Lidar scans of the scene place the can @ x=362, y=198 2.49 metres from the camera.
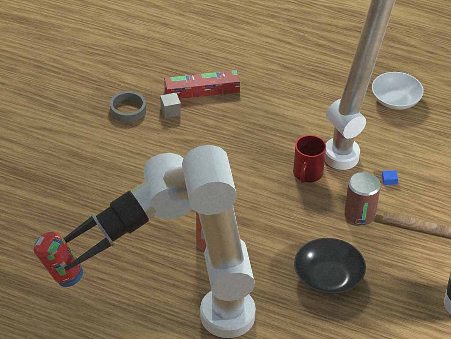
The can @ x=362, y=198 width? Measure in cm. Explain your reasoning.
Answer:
Distance = 249.0 cm (from the question)
Edge pixels: (346, 196), (377, 201)
Span in the image = sqrt((377 - 346)**2 + (201 - 196)**2) = 31 px
Focal length ~ 1180 px
True span = distance * span in the image / focal length = 249.0 * 31 / 1180 = 6.5 cm
